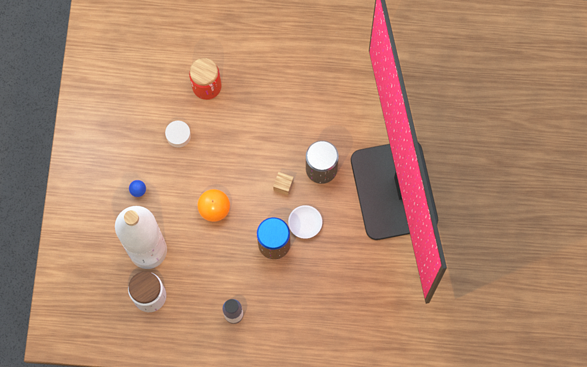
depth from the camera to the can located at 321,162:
9.8 feet
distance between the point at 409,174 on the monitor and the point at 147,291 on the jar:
2.1 feet
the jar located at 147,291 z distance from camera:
9.5 feet
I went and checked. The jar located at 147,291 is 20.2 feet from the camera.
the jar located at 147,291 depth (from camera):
20.2 feet
